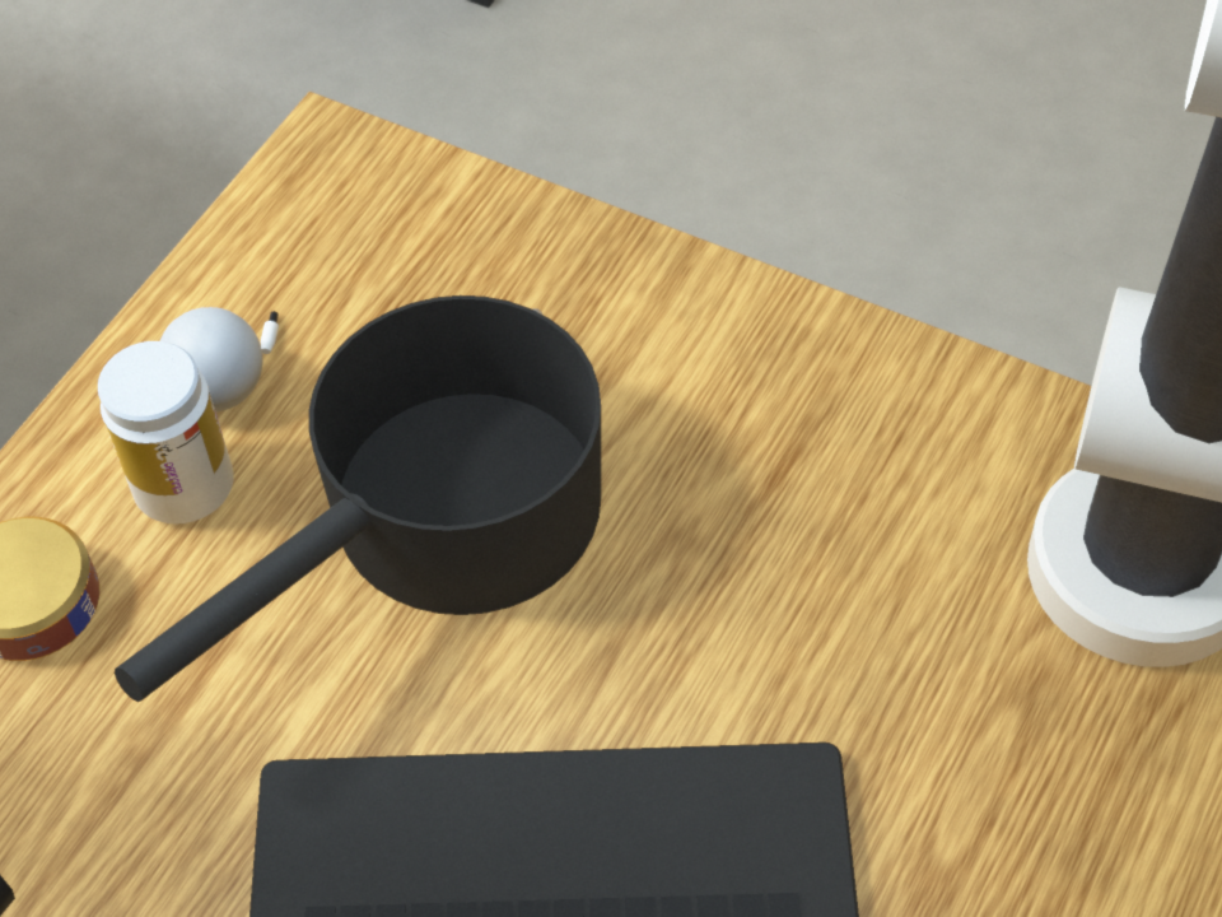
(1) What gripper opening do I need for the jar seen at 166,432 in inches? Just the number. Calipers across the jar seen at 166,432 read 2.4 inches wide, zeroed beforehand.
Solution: 2.4
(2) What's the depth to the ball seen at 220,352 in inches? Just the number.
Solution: 48.6
